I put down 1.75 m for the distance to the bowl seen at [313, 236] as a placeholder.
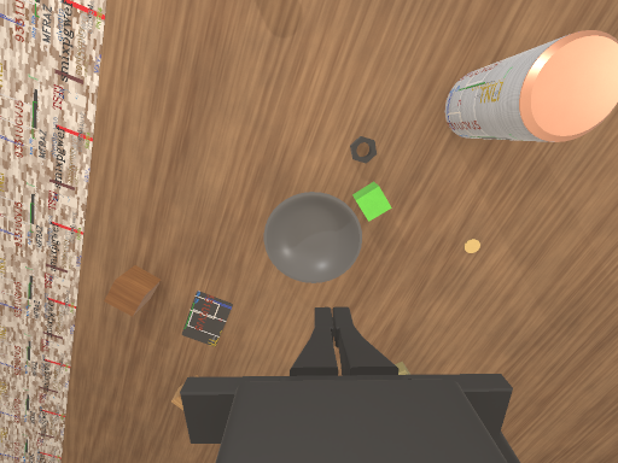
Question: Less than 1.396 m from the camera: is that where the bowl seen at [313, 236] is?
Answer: yep

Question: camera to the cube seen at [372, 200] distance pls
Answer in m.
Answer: 0.298

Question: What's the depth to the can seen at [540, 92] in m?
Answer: 0.176

